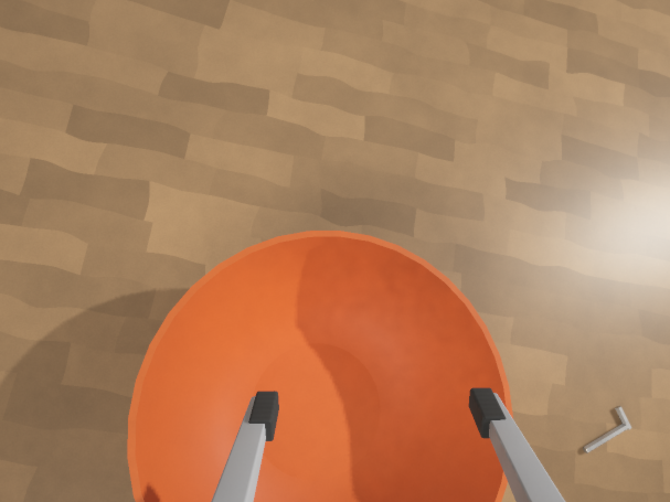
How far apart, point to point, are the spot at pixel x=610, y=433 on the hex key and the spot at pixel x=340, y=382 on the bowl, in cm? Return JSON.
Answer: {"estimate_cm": 17}
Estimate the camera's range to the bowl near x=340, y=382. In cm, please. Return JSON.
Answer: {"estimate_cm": 27.3}
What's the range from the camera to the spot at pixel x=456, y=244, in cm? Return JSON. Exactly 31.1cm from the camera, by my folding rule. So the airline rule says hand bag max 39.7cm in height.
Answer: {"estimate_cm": 31.1}
